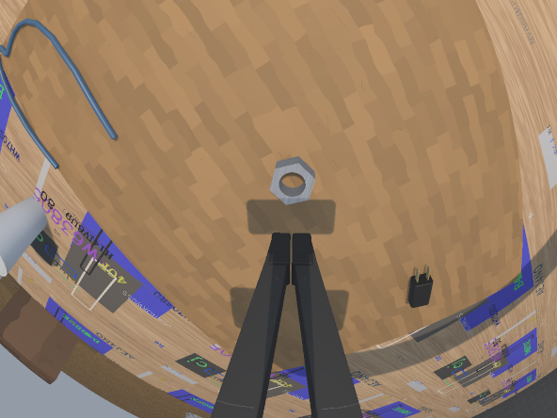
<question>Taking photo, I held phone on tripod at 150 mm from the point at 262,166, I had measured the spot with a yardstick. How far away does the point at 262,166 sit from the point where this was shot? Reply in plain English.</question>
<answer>It's 150 mm, as stated.</answer>
